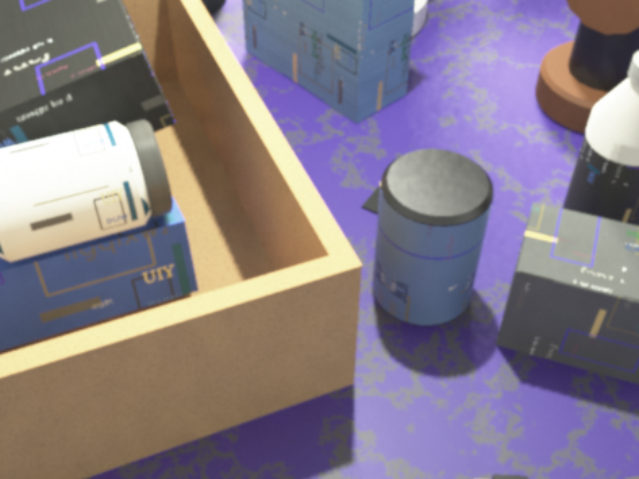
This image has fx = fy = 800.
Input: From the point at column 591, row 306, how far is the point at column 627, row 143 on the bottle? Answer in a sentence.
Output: The point at column 627, row 143 on the bottle and the point at column 591, row 306 are 4.7 in apart.
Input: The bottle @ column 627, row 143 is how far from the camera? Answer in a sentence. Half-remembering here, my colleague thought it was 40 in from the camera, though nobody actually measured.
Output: The distance from the camera to the bottle @ column 627, row 143 is 21.5 in.
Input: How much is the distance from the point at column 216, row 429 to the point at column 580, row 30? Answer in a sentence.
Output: The point at column 216, row 429 and the point at column 580, row 30 are 18.6 in apart.
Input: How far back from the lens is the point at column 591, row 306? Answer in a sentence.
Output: The point at column 591, row 306 is at a depth of 20 in.
